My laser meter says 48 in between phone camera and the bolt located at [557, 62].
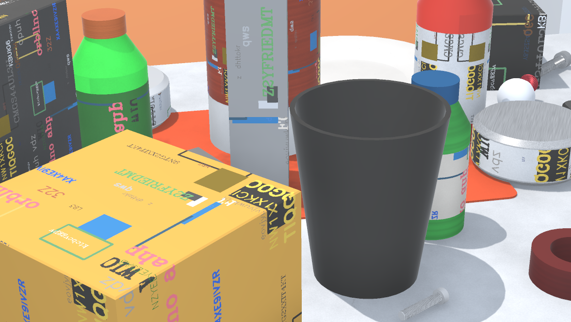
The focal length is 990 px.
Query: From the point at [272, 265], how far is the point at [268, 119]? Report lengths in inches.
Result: 9.6 in
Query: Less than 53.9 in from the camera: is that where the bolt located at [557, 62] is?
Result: yes
